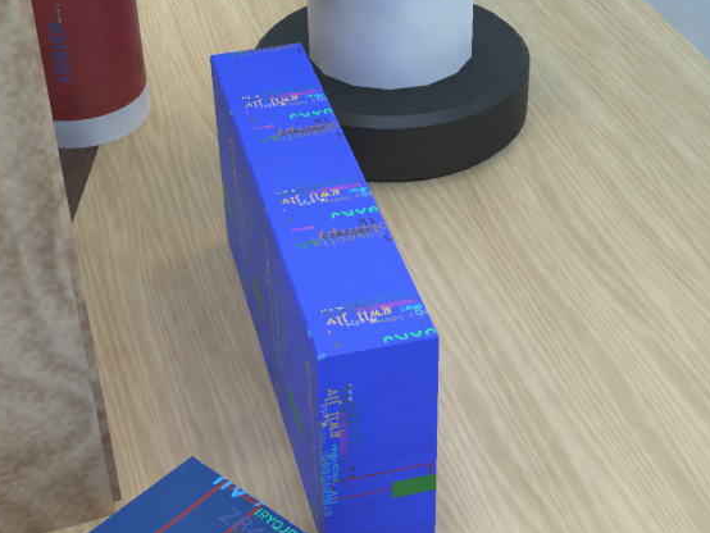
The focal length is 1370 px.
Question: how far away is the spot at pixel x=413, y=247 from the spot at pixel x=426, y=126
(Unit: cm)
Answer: Around 5.7cm.

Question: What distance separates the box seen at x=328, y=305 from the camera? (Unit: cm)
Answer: Around 40.8cm.

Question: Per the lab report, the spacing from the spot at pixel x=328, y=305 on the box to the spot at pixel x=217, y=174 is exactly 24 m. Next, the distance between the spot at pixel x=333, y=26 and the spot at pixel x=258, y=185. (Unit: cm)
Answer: Around 17.3cm.

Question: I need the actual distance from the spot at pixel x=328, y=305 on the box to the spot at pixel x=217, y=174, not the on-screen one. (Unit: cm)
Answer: About 23.5cm, going by the photo. Is 24 m a typo?

